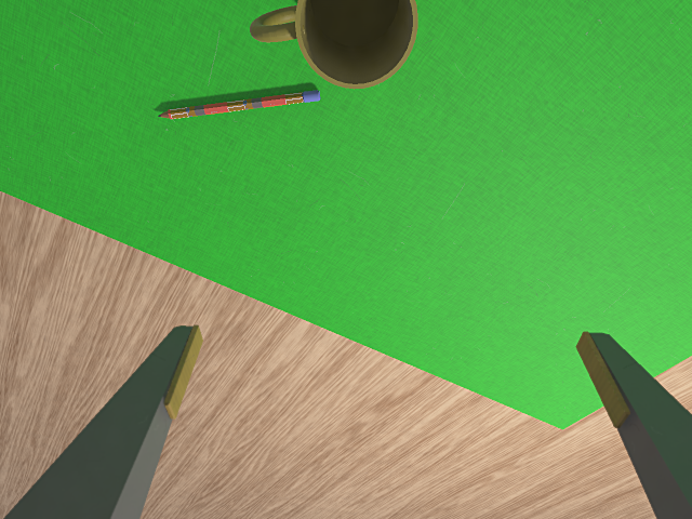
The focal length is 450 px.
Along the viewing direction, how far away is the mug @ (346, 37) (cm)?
36.2 centimeters

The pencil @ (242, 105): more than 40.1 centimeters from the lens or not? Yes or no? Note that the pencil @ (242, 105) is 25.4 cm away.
no

